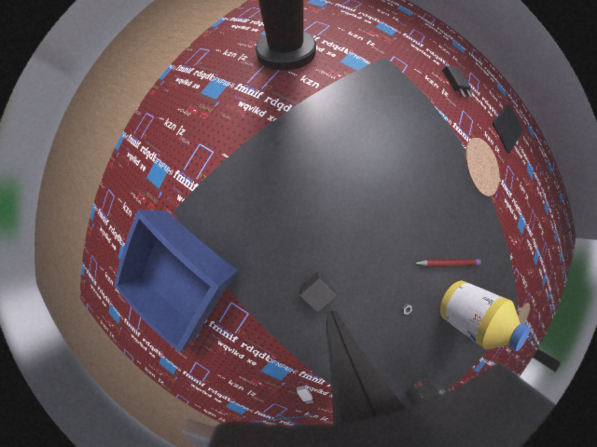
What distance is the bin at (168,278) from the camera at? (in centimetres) 22.7 cm
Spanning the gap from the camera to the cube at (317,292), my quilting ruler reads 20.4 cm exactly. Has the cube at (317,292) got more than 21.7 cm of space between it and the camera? no
